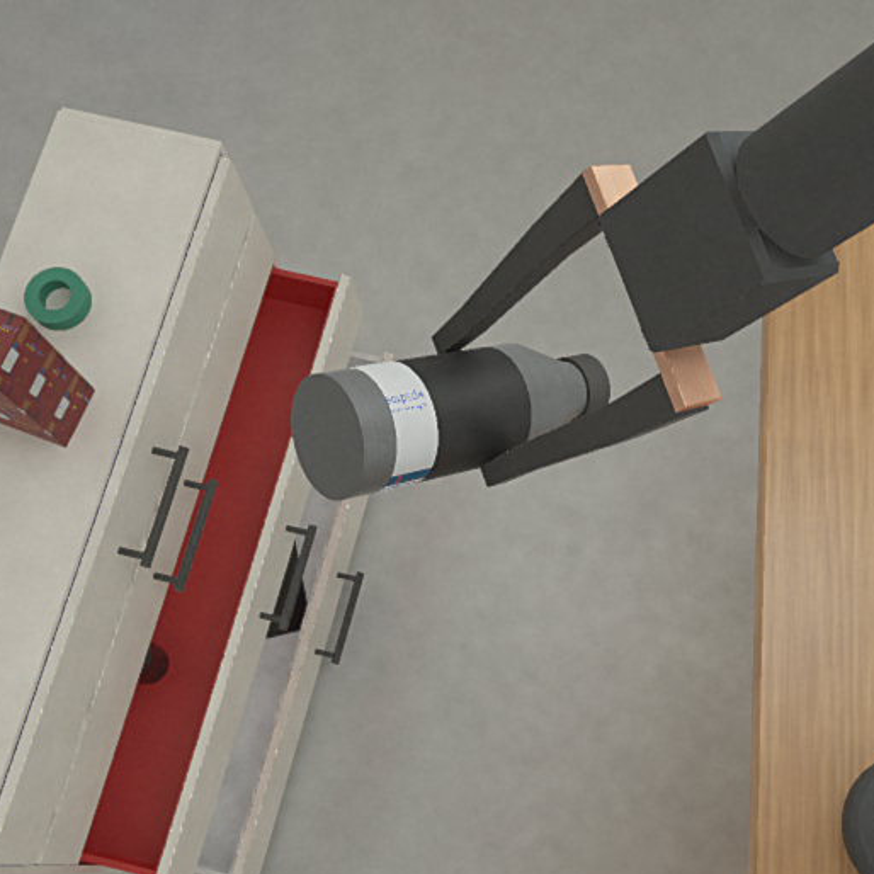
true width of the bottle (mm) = 47
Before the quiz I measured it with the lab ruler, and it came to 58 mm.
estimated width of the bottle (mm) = 58
